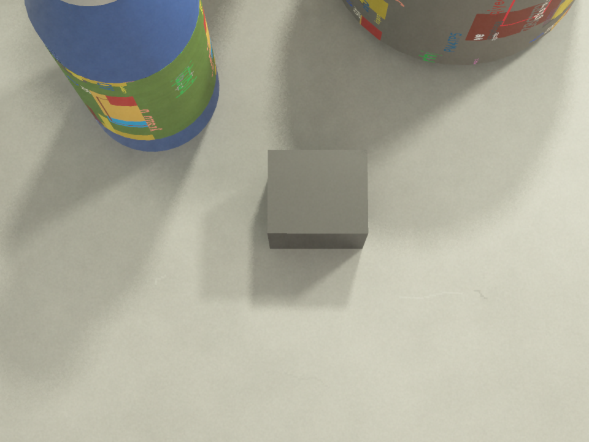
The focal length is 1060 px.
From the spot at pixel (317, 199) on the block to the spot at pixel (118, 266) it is 0.071 metres.
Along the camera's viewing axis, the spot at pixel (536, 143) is 0.343 metres out.
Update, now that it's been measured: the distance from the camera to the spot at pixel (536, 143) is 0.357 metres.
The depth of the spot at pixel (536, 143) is 0.357 metres.
